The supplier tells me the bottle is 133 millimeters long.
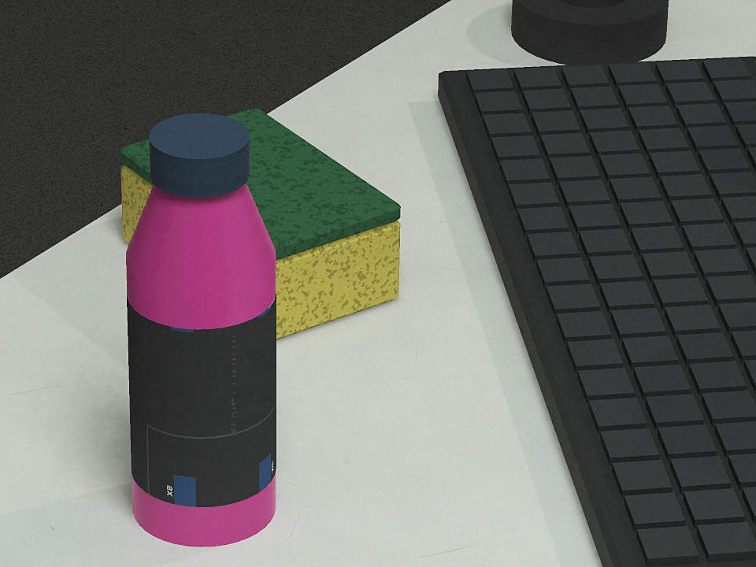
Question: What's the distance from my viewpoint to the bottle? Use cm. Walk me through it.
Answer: Real size = 13.3 cm, as given
Edges: (198, 113), (206, 546)
Size in pixels = sqrt((206 - 198)^2 + (546 - 113)^2) = 433 px
Focal length: about 3280 px
Distance = focal length * real size / size in pixels = 3280 * 13.3 / 433 = 100.7 cm
